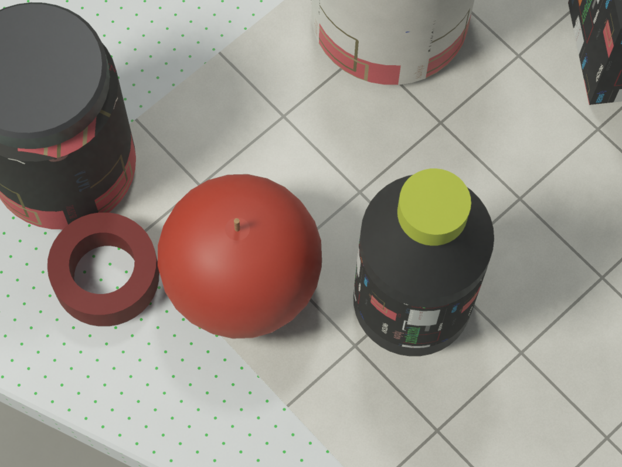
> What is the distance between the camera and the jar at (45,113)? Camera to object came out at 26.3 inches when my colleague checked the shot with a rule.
26.3 inches
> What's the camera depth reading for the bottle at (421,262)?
25.6 inches
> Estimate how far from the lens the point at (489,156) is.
30.9 inches
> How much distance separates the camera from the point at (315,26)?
31.2 inches
